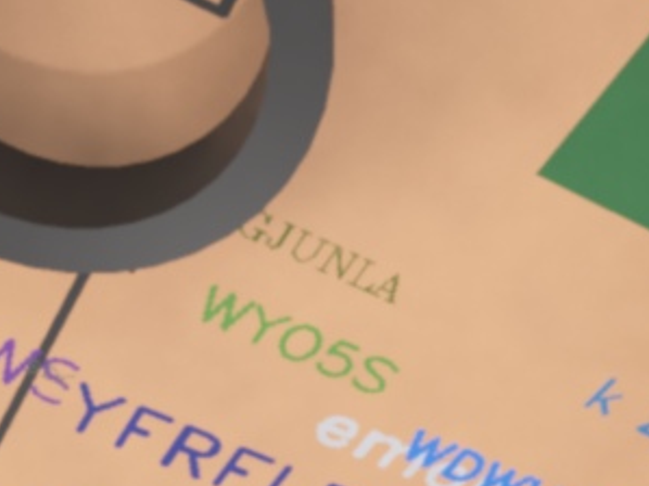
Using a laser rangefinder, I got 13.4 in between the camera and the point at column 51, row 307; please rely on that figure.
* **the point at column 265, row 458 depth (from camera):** 15 in
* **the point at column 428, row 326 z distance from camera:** 13.6 in
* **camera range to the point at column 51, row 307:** 13.4 in
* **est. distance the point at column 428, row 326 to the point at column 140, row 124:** 4.5 in
